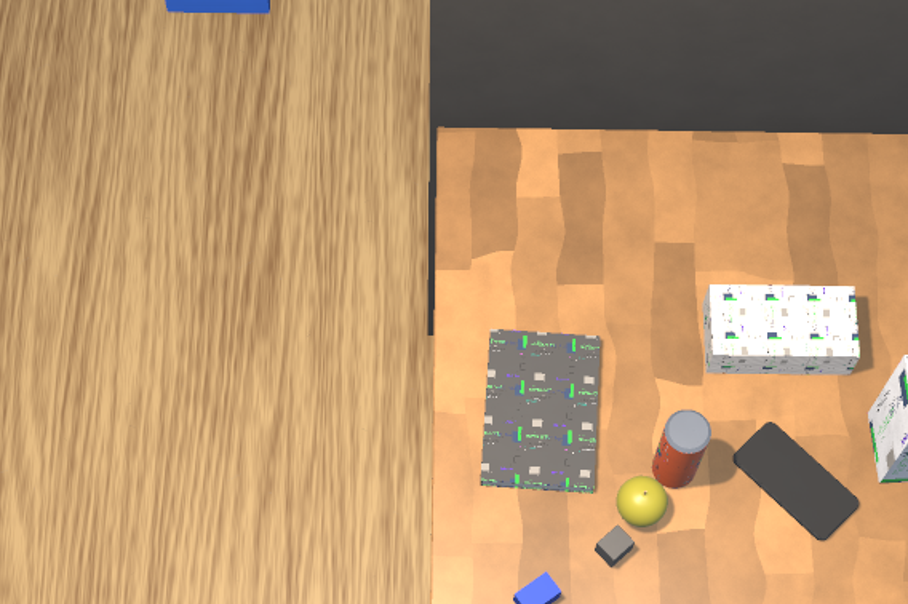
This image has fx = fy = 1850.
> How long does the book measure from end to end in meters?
Roughly 0.2 meters at its longest.
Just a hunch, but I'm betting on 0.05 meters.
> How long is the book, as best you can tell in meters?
Roughly 0.2 meters.
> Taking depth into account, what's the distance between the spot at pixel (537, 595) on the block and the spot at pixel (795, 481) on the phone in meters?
It comes to 0.34 meters.
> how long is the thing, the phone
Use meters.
0.15 meters.
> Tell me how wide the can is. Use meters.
Maybe 0.05 meters.
